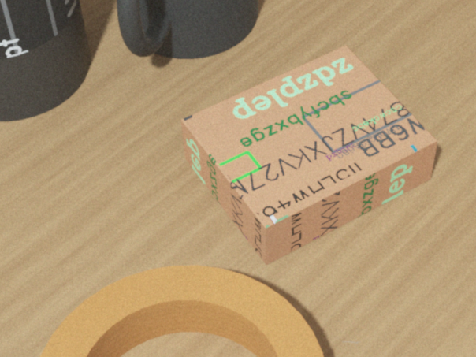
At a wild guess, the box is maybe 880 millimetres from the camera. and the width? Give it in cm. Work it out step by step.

Distance from the camera ≈ 45.8 cm
Endpoints: (214, 197), (398, 101)
Apparent size = √((398 - 214)² + (197 - 101)²) = 208 px
Focal length ≈ 1040 px
True size = distance from the camera · apparent size / focal length = 45.8 · 208 / 1040 = 9.2 cm
